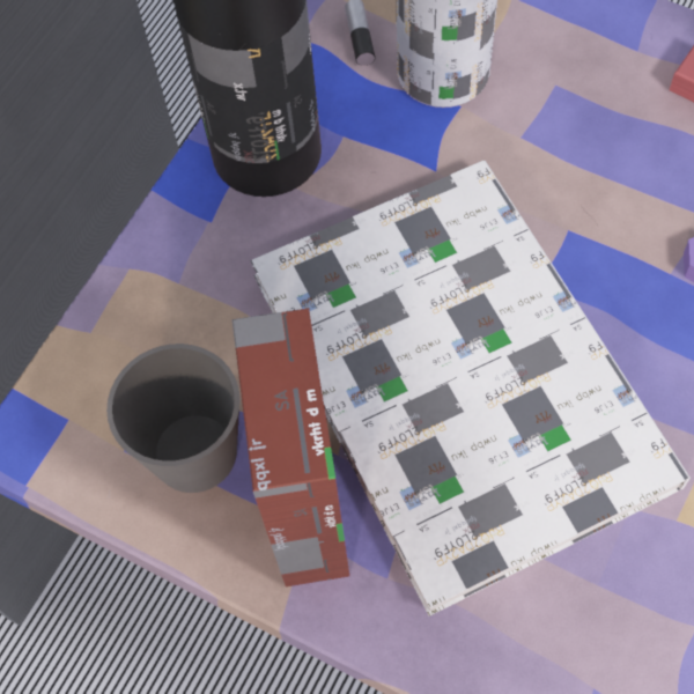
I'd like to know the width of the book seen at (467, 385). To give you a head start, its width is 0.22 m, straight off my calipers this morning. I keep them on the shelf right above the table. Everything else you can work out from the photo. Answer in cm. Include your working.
True size = 22.0 cm (as stated)
So the width is 22.0 cm.
